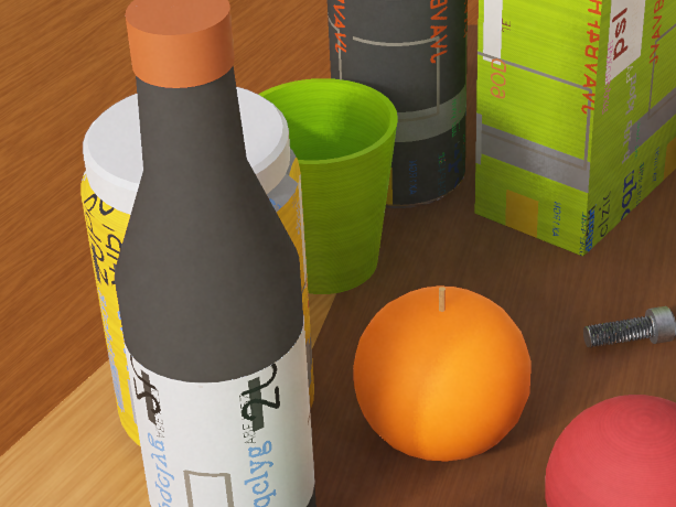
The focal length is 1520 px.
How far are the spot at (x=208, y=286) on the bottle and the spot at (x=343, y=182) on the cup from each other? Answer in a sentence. My estimate is 20 cm.
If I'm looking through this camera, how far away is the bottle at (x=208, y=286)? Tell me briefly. 46.5 cm from the camera.
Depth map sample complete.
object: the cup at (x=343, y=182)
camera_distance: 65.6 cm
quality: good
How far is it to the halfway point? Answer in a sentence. It works out to 32.8 cm.
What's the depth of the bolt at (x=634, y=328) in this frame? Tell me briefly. Depth: 65.8 cm.
